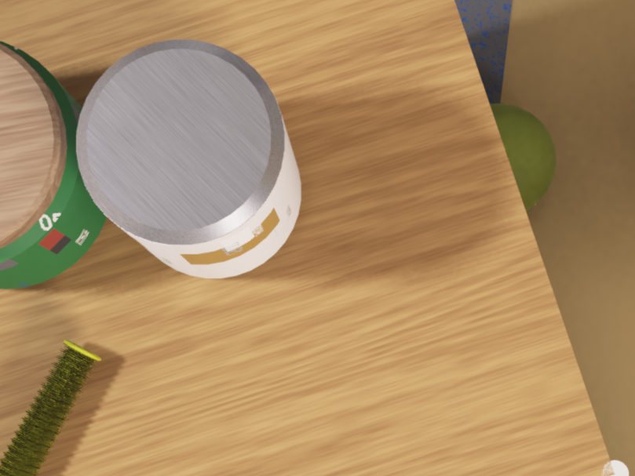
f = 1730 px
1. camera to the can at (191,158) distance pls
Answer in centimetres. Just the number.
54.2
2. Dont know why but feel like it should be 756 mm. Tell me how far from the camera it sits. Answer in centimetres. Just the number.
54.2
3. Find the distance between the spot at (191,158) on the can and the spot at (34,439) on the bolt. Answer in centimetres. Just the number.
15.2
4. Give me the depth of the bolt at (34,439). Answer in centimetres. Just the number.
63.7
